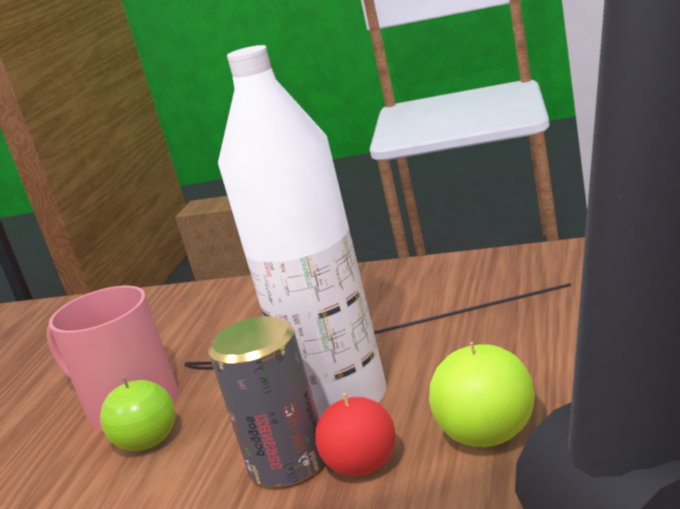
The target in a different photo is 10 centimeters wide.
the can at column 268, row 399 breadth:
6 centimeters
